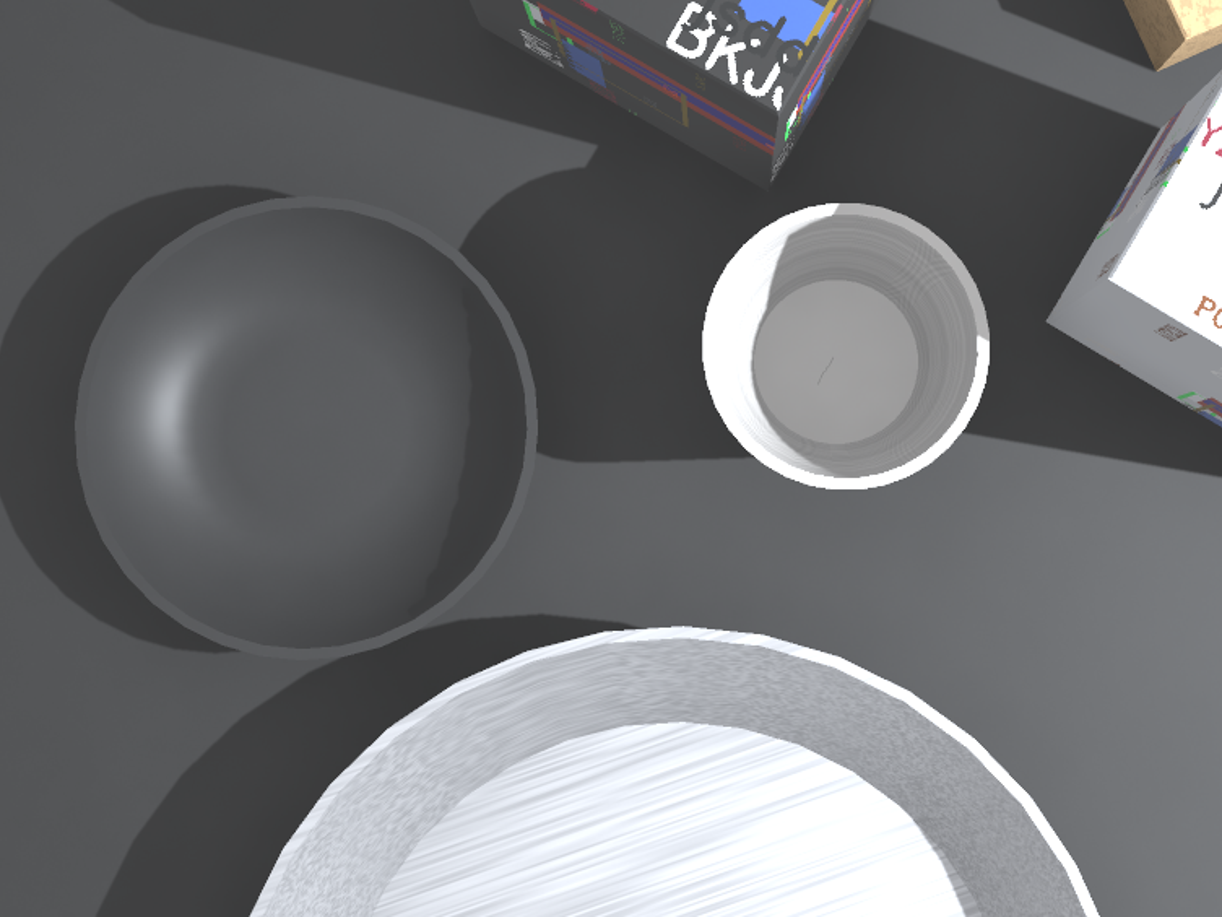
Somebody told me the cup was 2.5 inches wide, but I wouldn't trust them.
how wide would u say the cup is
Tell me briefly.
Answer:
Looks like 2.9 inches.
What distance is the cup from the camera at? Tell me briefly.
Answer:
Roughly 37.8 inches from the viewpoint.
